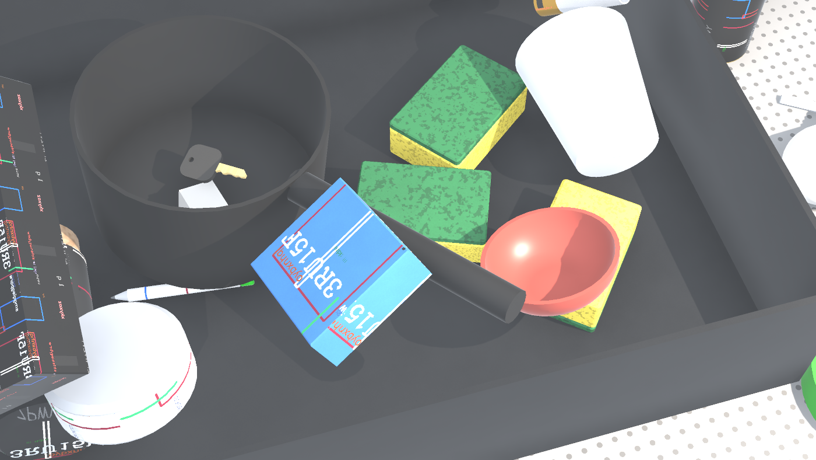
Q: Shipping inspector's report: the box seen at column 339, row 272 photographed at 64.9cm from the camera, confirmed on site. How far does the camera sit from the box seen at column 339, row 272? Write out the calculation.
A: Distance from the camera = 64.9 cm, as given
Answer: 64.9 cm
